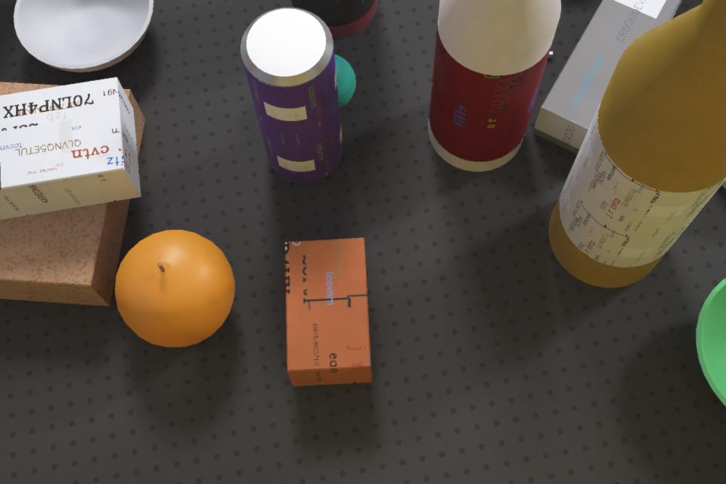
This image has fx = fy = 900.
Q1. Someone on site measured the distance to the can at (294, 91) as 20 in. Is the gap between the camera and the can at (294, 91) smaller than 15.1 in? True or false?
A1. false

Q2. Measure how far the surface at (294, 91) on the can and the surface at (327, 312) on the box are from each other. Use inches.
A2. It comes to 5.3 in.

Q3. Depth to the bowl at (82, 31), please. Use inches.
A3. The depth is 26.3 in.

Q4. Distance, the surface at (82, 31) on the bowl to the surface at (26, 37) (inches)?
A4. It comes to 1.6 in.

